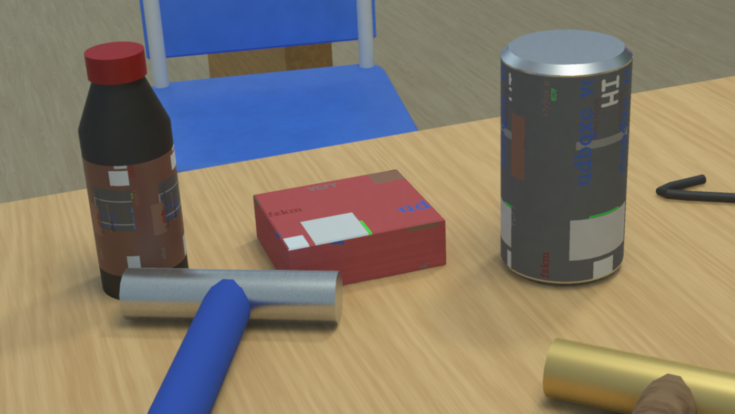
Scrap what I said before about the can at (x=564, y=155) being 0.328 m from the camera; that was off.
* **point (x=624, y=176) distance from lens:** 0.632 m
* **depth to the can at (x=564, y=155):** 0.608 m
